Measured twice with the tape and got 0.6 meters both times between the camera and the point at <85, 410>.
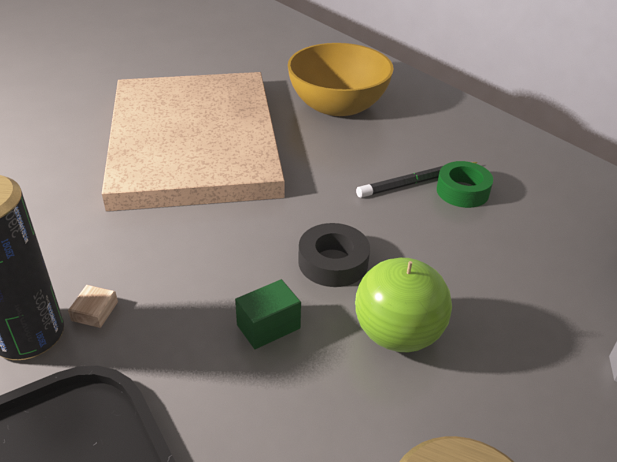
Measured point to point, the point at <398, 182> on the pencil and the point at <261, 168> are 0.185 meters apart.
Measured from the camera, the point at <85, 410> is 0.6 meters away.
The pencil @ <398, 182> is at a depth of 0.877 meters.
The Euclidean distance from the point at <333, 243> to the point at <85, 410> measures 0.336 meters.
